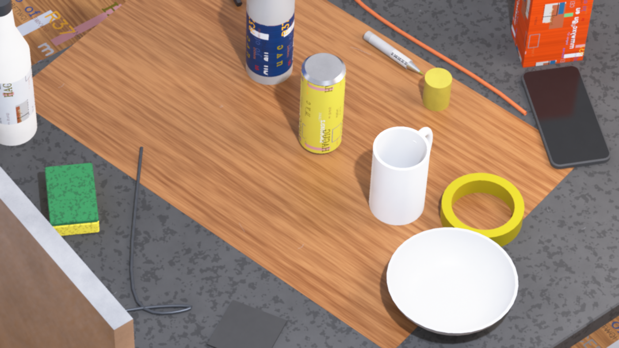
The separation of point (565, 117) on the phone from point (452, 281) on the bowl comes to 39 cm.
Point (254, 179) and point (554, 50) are 56 cm apart.
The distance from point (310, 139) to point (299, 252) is 21 cm.
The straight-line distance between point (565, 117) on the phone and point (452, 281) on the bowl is 39 cm.
